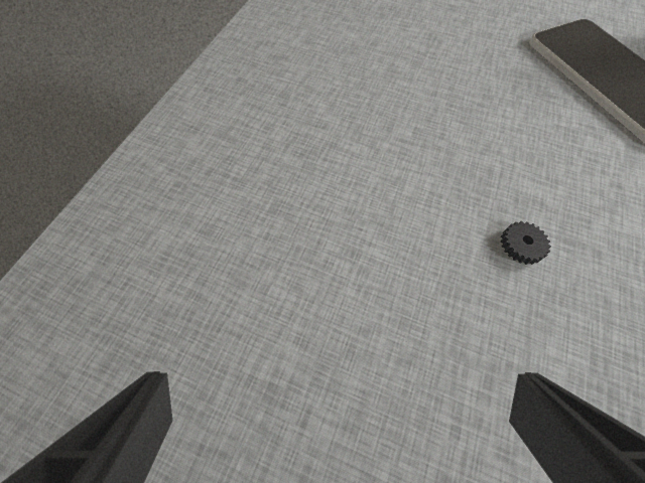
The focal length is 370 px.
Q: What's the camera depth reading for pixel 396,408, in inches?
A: 7.9
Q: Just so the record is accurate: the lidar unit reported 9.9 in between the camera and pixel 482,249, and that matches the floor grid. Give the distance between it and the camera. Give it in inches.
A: 9.9
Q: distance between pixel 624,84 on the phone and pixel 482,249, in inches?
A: 8.7
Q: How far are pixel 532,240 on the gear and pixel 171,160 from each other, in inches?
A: 10.3
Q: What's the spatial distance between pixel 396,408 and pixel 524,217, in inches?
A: 6.4
